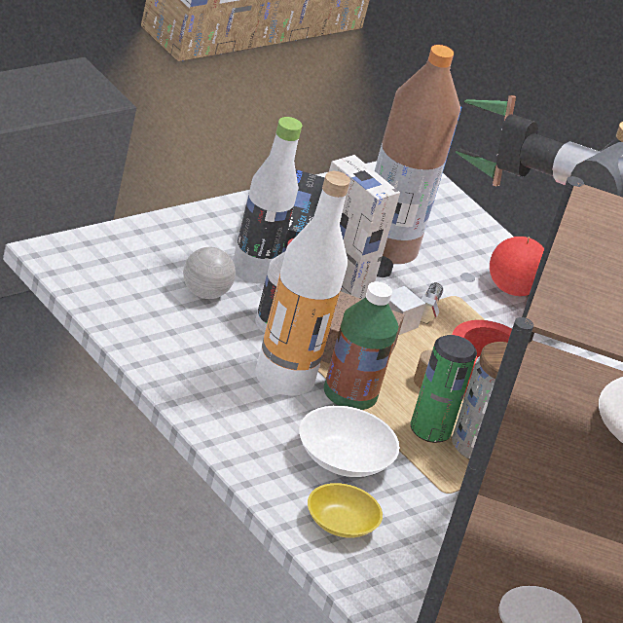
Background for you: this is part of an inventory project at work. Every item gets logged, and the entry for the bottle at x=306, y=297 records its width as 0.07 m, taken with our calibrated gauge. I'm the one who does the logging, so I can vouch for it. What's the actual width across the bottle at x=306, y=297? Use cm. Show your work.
Actual size = 7.0 cm (given)
There's nothing to calculate: the width is 7.0 cm.
